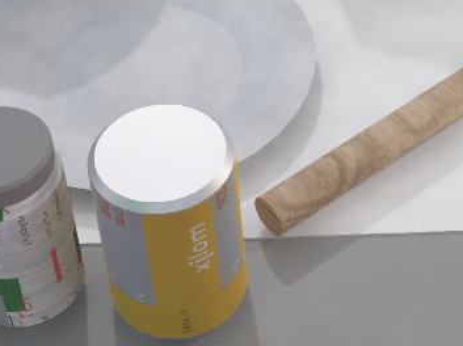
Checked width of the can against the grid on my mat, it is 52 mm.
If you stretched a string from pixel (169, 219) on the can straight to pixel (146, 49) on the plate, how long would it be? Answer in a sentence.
I get 179 mm.
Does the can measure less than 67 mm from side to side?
yes
